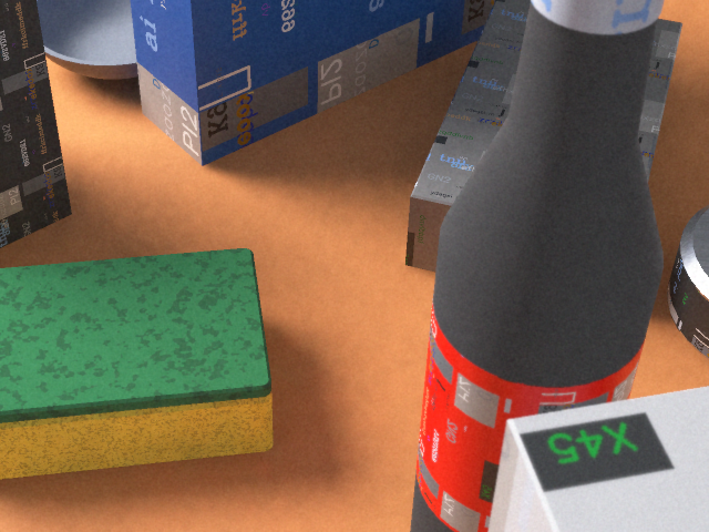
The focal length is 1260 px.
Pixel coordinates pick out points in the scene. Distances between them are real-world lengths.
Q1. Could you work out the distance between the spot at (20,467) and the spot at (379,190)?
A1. 20.9 centimetres.

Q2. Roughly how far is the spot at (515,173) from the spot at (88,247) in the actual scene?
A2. 27.6 centimetres.

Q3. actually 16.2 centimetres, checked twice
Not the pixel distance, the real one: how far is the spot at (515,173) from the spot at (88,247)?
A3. 16.2 centimetres.

